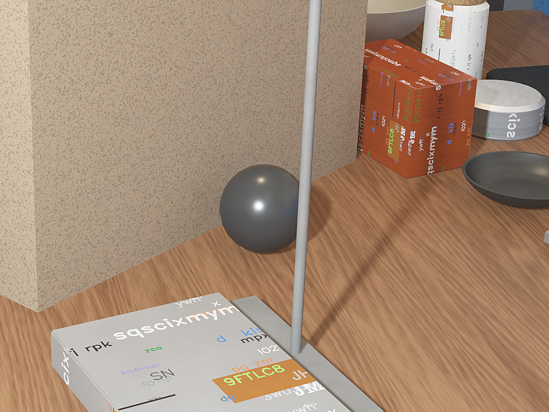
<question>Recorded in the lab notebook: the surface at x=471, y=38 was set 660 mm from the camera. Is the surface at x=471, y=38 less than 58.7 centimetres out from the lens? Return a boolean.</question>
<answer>false</answer>
